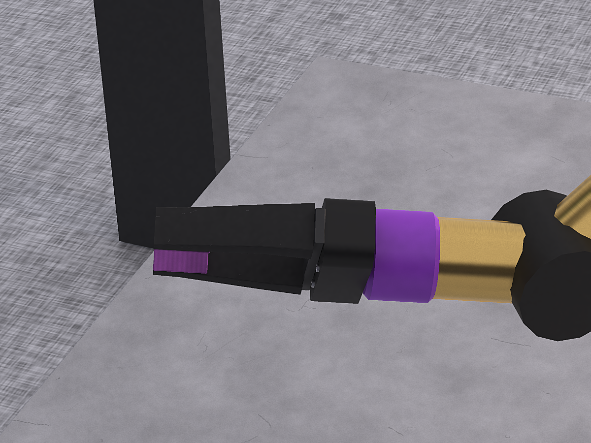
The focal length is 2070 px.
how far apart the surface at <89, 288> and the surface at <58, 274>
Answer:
0.06 meters
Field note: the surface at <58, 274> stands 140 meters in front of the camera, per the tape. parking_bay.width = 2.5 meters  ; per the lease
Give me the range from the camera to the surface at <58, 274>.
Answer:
About 2.78 meters, going by the photo. Is 140 meters a typo?
